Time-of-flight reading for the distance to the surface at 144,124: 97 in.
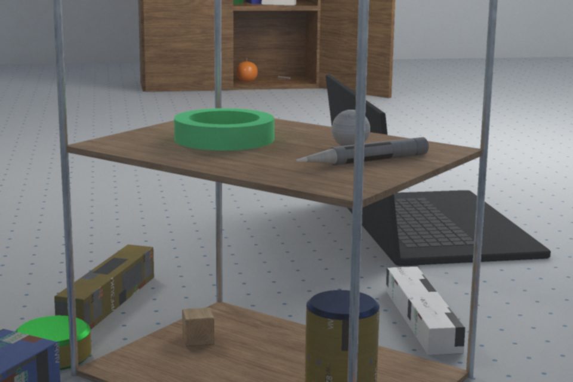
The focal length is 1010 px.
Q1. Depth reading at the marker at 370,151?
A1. 39 in

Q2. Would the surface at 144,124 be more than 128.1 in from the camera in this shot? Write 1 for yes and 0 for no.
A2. 0

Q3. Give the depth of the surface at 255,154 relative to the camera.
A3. 40.2 in

